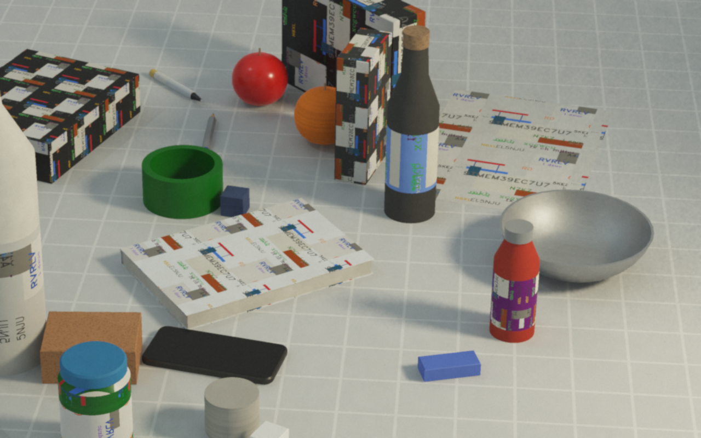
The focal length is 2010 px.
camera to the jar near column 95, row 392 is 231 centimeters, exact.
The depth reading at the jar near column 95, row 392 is 231 centimeters.
